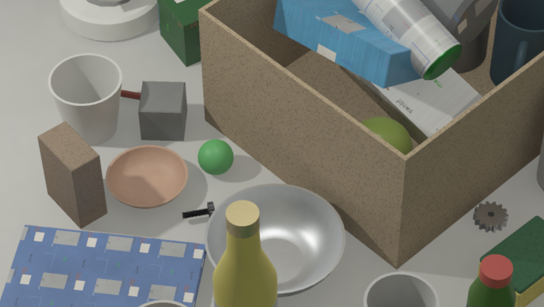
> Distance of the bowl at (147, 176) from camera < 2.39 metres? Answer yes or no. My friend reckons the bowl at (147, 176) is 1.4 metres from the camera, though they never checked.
Yes.
